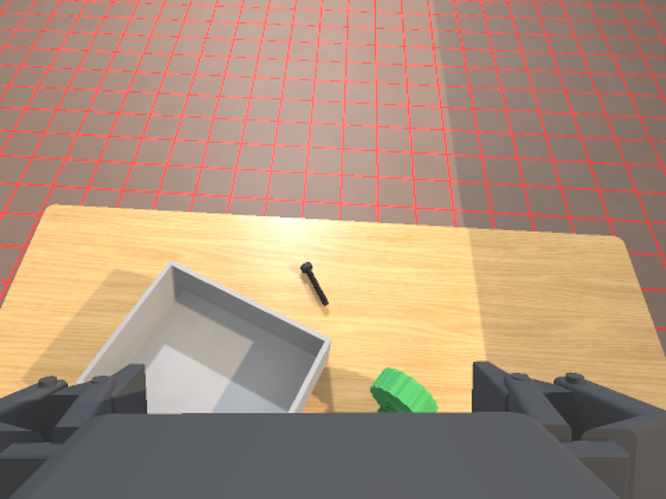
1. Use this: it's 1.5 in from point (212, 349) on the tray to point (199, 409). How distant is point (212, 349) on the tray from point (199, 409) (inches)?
1.5 in
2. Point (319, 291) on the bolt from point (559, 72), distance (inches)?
About 13.6 in
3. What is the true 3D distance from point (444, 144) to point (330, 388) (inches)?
About 9.4 in
